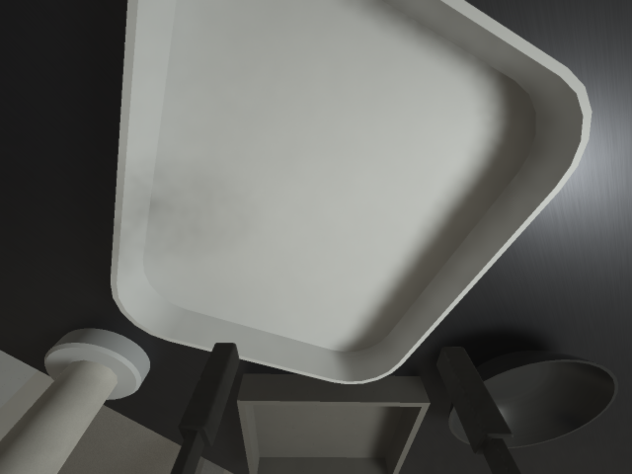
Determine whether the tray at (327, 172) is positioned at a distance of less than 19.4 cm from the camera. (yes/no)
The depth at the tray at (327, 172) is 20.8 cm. No.
